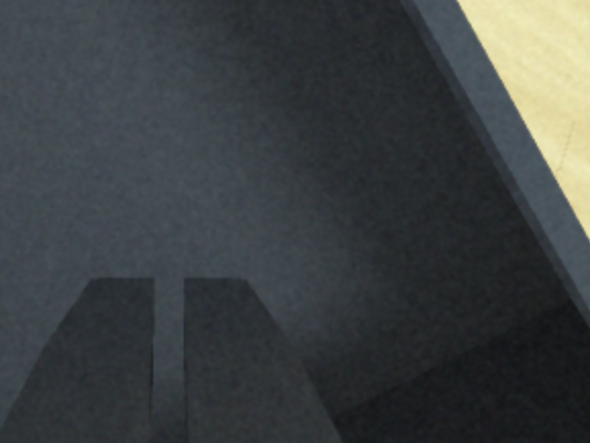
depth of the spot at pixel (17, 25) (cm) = 18.3
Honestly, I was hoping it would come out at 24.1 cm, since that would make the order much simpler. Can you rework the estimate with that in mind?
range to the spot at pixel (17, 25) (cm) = 18.3
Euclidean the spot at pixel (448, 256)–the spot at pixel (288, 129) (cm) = 4.2
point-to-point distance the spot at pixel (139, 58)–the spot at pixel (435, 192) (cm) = 6.2
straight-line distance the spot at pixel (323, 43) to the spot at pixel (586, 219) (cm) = 6.6
